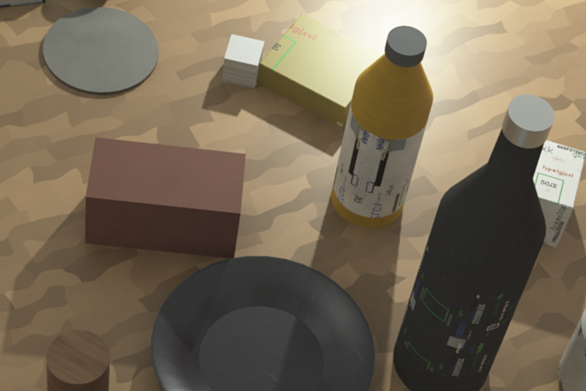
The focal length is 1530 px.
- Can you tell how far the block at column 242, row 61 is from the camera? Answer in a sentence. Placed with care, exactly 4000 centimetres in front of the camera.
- That 4000 centimetres doesn't fit this picture. I'd estimate 132.3 centimetres.
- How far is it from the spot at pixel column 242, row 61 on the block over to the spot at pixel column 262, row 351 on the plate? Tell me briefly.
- 27.7 centimetres or so.
